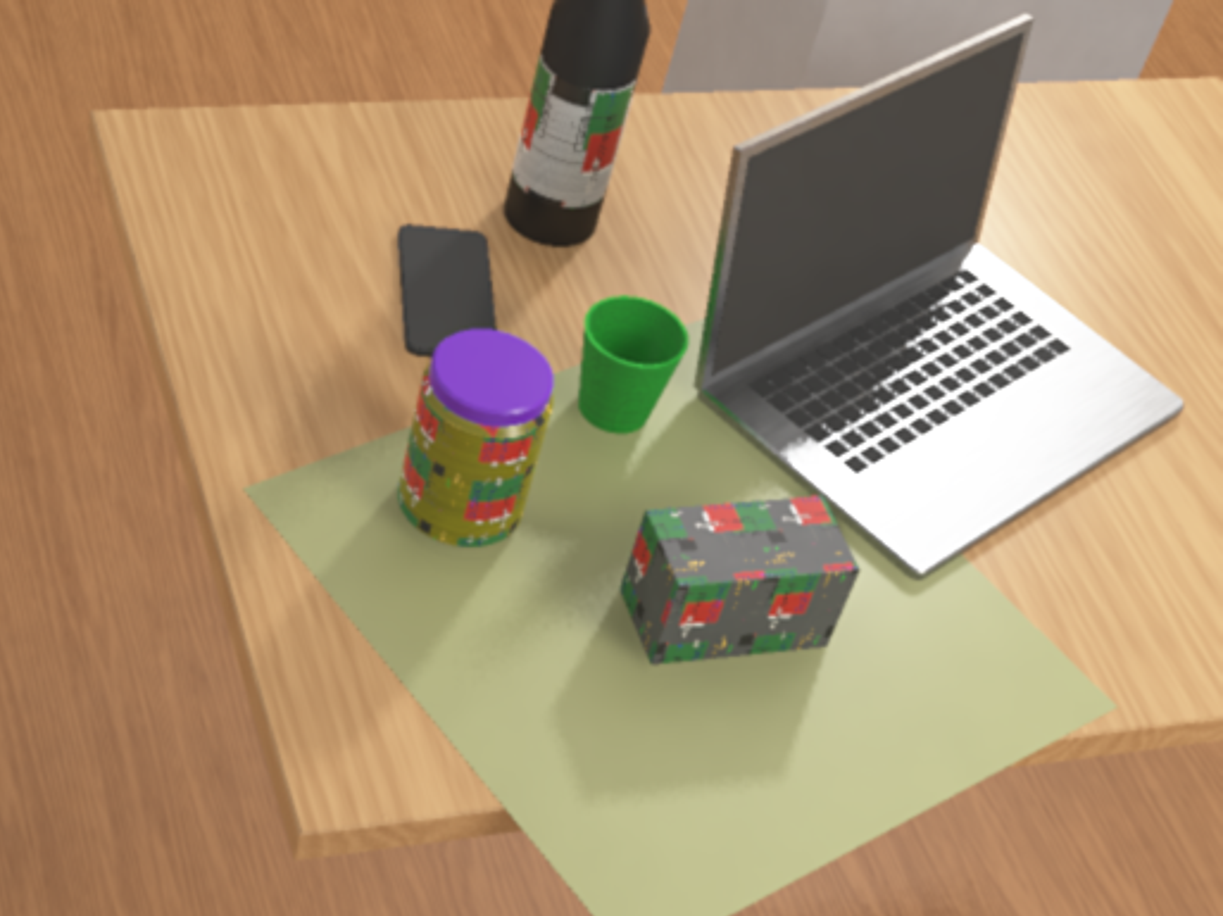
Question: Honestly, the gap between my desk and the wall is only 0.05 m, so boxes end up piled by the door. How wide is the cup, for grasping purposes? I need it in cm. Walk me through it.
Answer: Distance ≈ 171.4 cm
Endpoints: (583, 343), (666, 384)
Size in the image = √((666 − 583)² + (384 − 343)²) = 93 px
Focal length ≈ 2430 px
Physical size = distance × size in the image / focal length = 171.4 × 93 / 2430 = 6.6 cm
